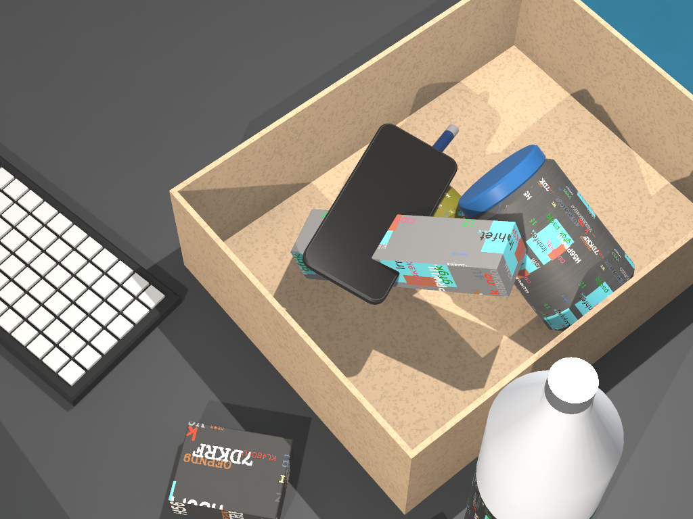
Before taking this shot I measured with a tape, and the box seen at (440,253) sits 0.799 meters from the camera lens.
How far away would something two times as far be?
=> 1.598 meters.
